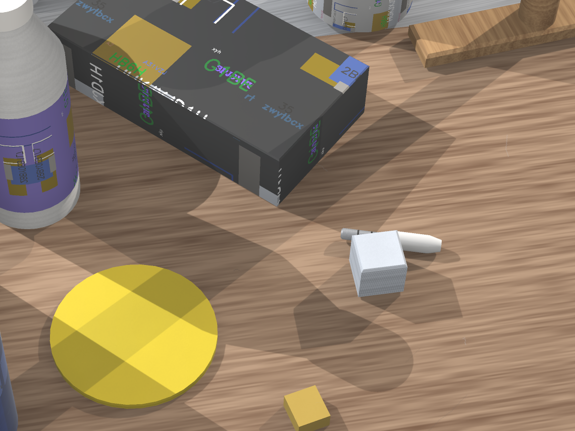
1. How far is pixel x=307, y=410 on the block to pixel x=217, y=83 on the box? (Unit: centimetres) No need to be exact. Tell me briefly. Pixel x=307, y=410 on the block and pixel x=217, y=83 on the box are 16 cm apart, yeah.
According to the information above, 16 cm.
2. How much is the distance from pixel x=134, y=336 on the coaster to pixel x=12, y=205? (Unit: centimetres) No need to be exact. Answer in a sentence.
It comes to 8 cm.
